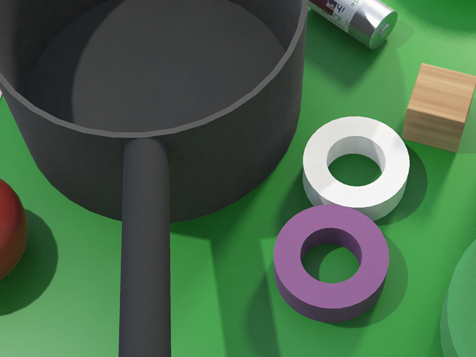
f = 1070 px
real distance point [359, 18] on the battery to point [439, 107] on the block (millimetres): 79
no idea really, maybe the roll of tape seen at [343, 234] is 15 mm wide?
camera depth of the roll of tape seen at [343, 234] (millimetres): 567
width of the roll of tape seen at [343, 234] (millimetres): 59
